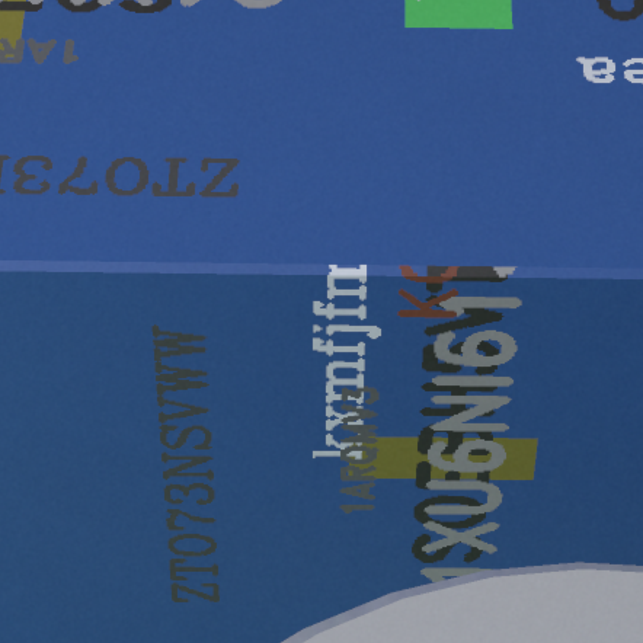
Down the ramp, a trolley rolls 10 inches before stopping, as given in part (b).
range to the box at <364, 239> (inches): 10
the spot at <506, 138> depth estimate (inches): 10
